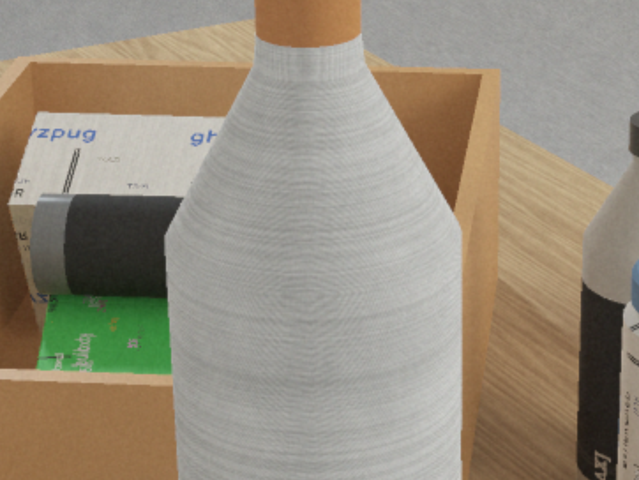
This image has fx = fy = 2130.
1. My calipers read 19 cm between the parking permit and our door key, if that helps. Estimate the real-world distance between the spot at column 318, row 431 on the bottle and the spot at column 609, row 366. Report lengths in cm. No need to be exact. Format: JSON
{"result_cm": 32}
